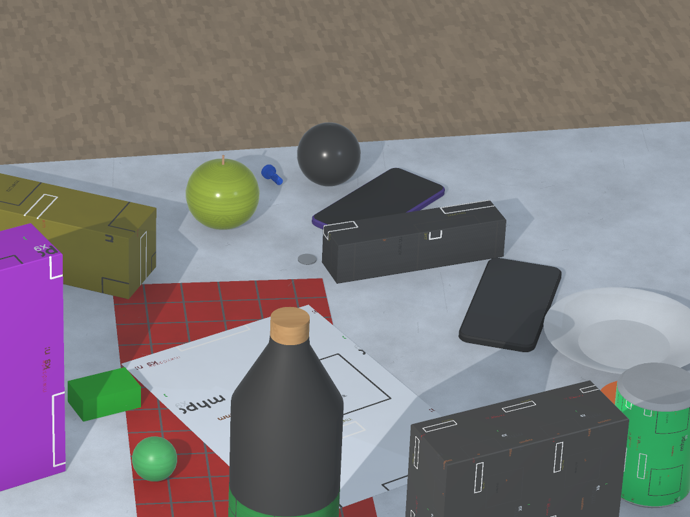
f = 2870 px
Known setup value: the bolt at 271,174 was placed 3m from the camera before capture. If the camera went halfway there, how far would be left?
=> 1.5m
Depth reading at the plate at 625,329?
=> approximately 2.78m
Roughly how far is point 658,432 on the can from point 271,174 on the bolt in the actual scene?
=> approximately 0.67m
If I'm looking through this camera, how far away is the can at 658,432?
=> approximately 2.48m
